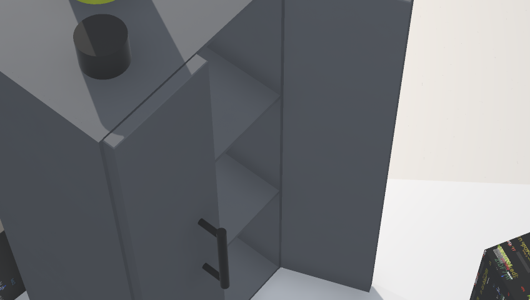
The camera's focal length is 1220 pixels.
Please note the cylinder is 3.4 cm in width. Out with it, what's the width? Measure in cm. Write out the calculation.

Real size ≈ 3.4 cm (given)
So the width is 3.4 cm.
